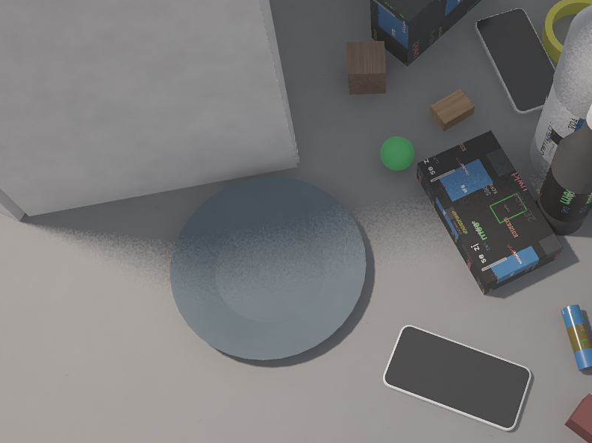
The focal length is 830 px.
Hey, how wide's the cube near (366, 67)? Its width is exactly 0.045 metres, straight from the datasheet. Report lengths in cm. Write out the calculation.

Actual size = 4.5 cm (as stated)
No estimate is needed, so the answer is 4.5 cm.
